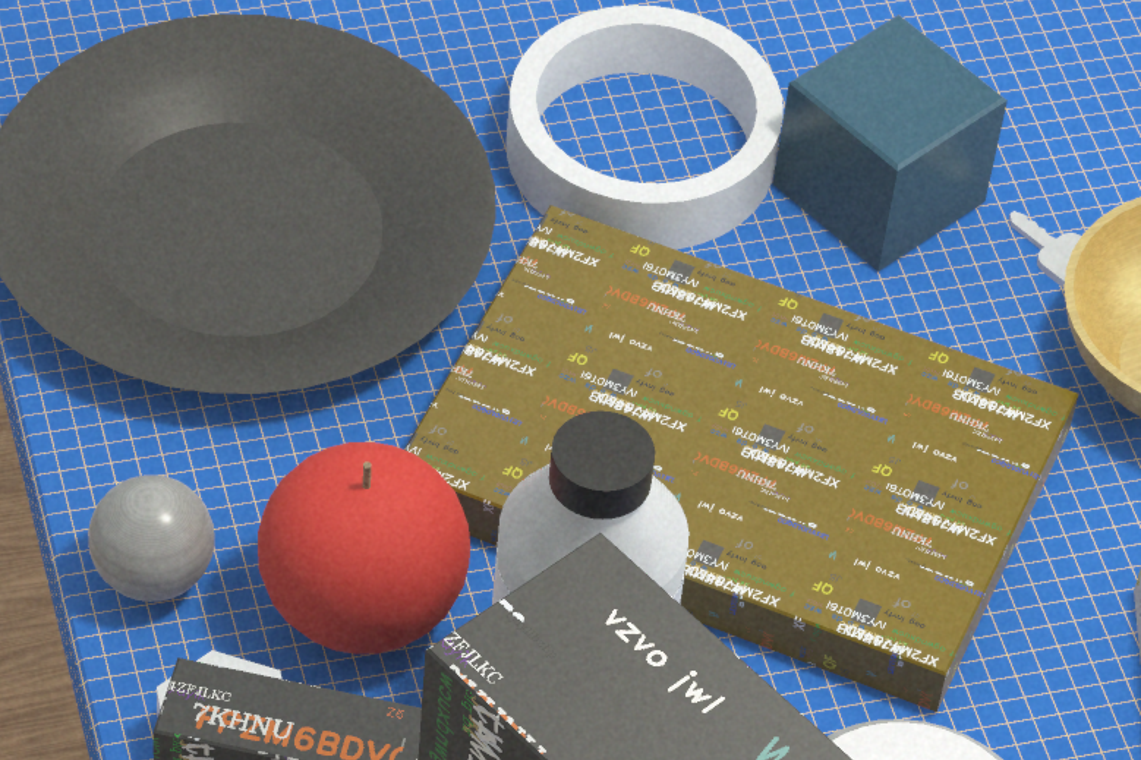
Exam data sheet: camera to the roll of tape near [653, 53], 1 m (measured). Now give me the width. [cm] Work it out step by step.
Depth = 100.0 cm (your figure)
Endpoints: (512, 86), (775, 155)
Apparent size = sqrt((775 - 512)^2 + (155 - 86)^2) = 272 px
Focal length: about 4040 px
Actual size = depth * apparent size / focal length = 100.0 * 272 / 4040 = 6.7 cm
